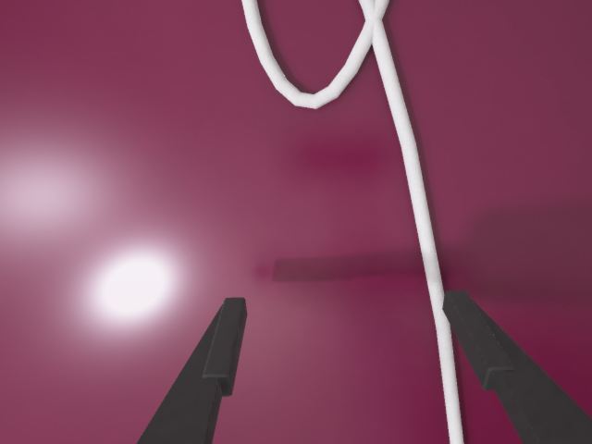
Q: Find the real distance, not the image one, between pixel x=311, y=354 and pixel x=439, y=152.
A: about 82 mm
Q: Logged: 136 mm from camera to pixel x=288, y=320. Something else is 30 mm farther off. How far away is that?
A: 166 mm
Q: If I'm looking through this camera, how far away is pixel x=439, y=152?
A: about 121 mm
